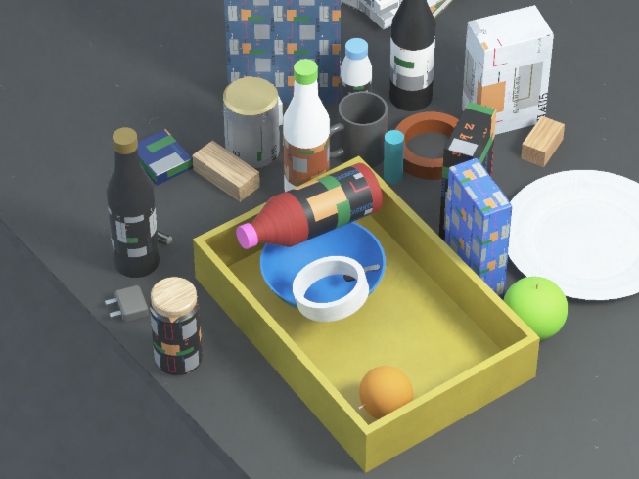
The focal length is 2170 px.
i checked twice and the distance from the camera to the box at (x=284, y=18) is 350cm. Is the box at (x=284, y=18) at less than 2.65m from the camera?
No

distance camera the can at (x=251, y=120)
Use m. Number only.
3.45

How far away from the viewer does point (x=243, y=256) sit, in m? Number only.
3.4

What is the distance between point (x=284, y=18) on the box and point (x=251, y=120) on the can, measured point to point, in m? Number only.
0.18

